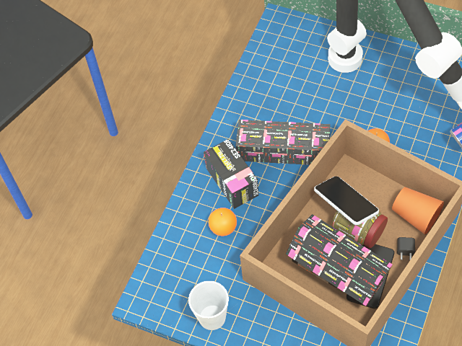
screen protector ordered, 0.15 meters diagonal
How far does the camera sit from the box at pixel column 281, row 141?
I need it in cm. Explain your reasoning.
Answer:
Physical size ~ 19.9 cm
Endpoints: (236, 140), (325, 144)
Size in pixels = sqrt((325 - 236)**2 + (144 - 140)**2) = 89 px
Focal length ~ 910 px
Depth = focal length * physical size / size in pixels = 910 * 19.9 / 89 = 203.5 cm
